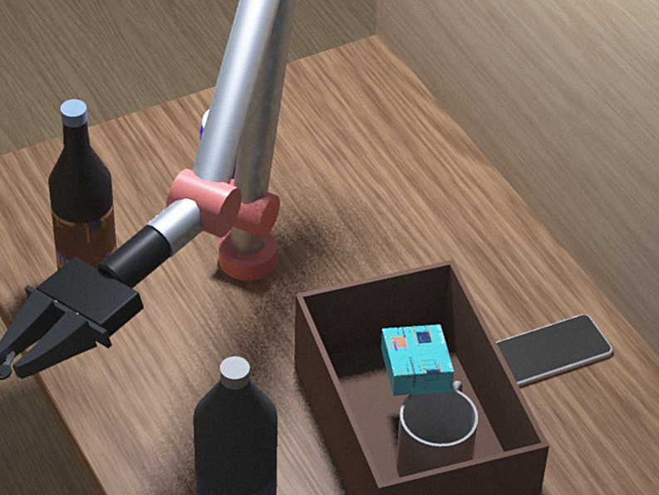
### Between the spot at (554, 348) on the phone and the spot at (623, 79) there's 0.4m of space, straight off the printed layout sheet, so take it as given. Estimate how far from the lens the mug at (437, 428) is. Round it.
2.5m

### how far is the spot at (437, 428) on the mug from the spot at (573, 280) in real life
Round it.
0.4m

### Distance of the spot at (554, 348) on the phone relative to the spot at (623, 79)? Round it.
0.4m

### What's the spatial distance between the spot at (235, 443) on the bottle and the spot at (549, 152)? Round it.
0.8m

